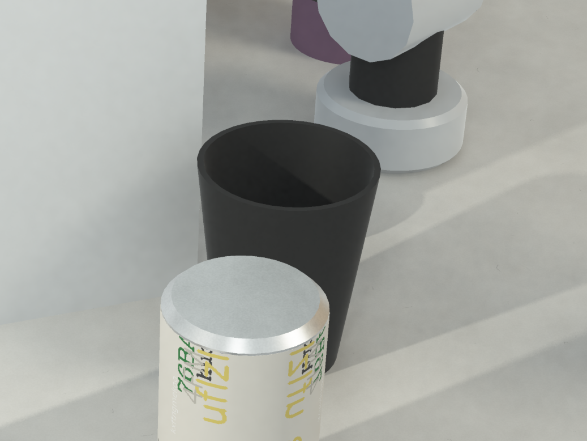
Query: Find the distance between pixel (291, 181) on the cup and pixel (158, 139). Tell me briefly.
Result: Somewhere around 2.7 inches.
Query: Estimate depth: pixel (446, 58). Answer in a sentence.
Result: It's 45.2 inches away.
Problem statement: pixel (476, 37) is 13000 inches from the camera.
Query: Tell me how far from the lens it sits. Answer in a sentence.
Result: About 46.4 inches, going by the photo. Is 13000 inches a typo?
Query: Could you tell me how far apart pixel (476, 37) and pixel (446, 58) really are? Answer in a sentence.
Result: I get 1.7 inches.
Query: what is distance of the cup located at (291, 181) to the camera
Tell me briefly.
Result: Roughly 33.3 inches from the viewpoint.
